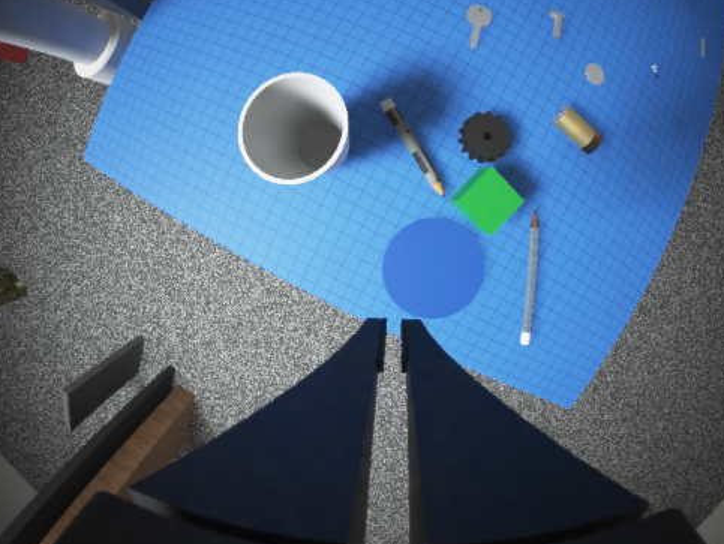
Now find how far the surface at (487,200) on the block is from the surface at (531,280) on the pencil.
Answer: 10.6 cm.
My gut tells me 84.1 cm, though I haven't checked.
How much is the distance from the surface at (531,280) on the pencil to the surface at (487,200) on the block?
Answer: 10.6 cm.
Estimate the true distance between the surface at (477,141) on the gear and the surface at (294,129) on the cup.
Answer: 16.4 cm.
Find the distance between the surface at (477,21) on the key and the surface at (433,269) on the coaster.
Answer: 25.6 cm.
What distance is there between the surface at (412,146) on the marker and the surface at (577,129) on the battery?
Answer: 16.4 cm.
